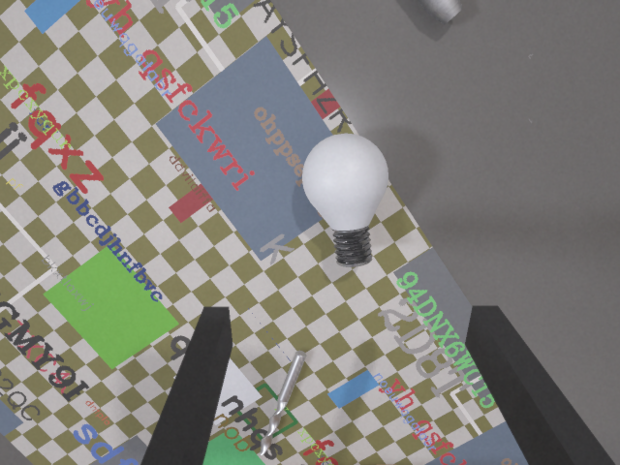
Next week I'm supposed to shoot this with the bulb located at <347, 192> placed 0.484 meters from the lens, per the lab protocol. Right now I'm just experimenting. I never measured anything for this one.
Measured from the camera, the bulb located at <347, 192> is 0.13 meters away.
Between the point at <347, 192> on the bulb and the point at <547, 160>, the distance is 0.086 meters.
